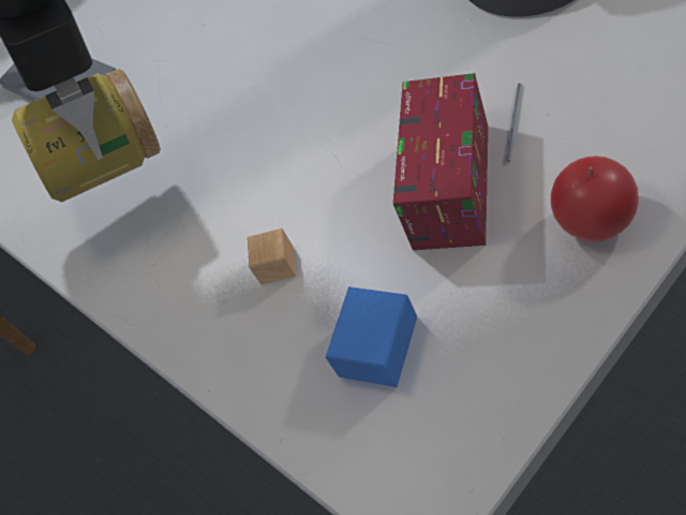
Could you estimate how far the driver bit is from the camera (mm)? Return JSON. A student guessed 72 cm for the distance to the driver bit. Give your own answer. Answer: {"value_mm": 850}
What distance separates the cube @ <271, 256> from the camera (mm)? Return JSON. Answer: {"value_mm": 814}
